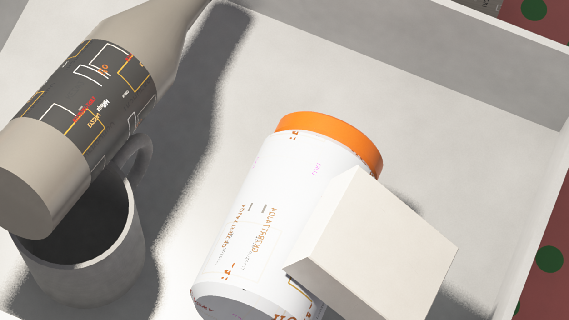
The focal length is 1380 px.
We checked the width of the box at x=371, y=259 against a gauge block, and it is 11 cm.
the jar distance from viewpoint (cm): 102
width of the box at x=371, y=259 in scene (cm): 11
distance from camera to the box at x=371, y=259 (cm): 100
